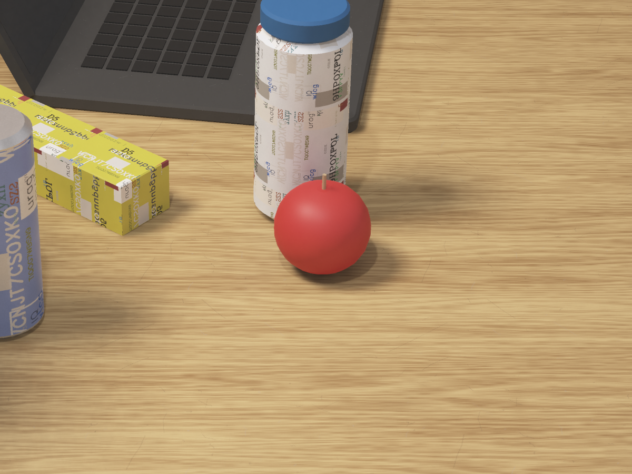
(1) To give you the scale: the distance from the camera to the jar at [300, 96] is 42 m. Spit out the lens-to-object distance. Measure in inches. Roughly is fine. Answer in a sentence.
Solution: It looks closer to 42in, so I'd double-check that 42 m.
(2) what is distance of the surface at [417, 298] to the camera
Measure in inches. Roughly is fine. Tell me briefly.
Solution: Depth: 42in.
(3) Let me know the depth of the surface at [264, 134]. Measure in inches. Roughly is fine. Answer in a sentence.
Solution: I'd estimate 43in.
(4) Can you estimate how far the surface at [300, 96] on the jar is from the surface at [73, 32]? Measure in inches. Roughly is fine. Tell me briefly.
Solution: 13in
